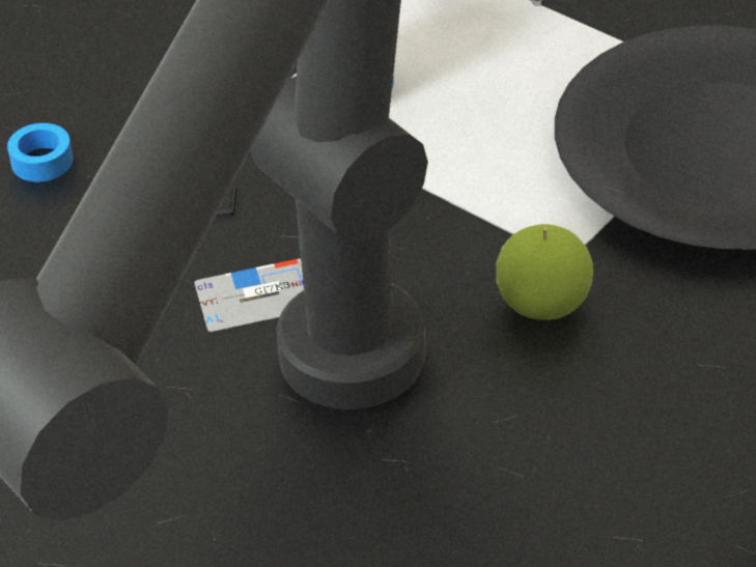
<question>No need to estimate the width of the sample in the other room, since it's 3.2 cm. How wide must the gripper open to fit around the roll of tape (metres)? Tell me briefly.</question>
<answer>My estimate is 0.05 m.</answer>
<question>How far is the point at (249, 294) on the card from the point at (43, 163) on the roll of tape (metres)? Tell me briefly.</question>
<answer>Close to 0.21 m.</answer>
